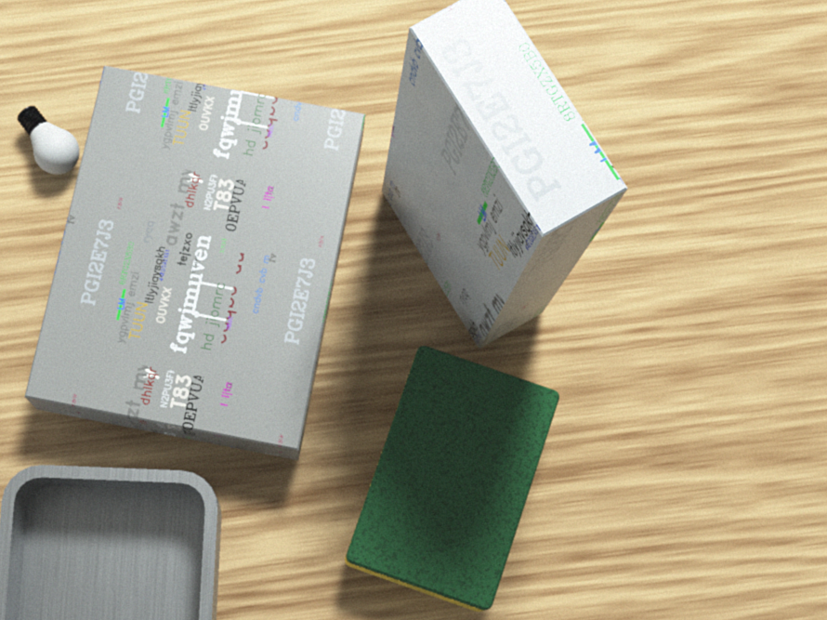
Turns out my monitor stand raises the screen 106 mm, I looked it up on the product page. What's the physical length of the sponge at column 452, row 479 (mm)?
110 mm.
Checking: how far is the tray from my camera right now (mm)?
639 mm.
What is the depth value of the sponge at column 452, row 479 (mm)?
627 mm.
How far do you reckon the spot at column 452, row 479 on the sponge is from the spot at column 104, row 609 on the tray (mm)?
176 mm.
